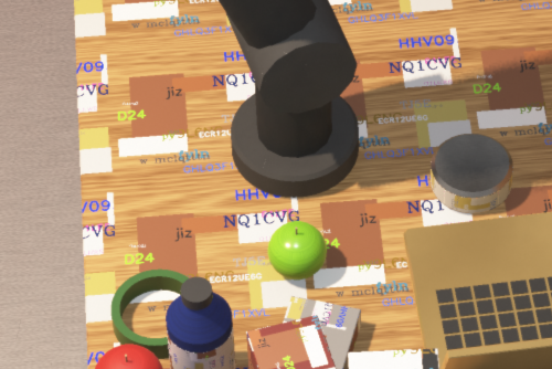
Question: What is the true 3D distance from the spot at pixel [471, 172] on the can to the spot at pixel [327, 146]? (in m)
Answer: Estimated: 0.15 m.

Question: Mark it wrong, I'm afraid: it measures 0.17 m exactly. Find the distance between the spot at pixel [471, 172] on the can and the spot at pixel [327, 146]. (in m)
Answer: The stated value is 0.17 m.

